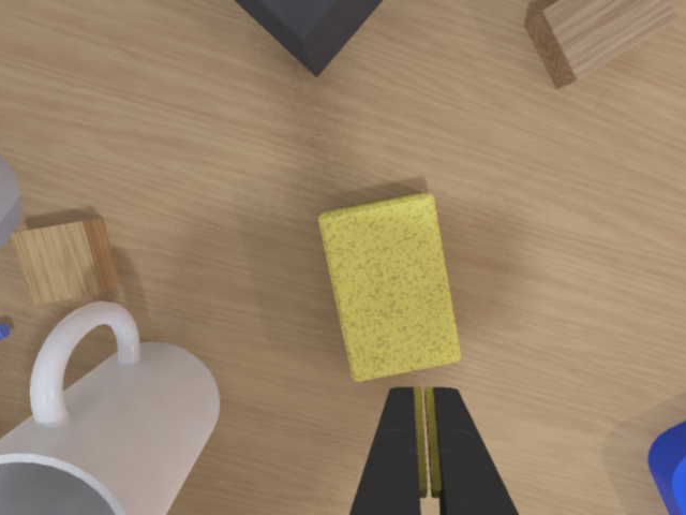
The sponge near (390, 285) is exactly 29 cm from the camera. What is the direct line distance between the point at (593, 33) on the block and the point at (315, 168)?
around 18 cm
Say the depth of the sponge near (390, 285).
29 cm
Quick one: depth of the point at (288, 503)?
around 35 cm
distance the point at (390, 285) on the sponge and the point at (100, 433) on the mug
around 16 cm
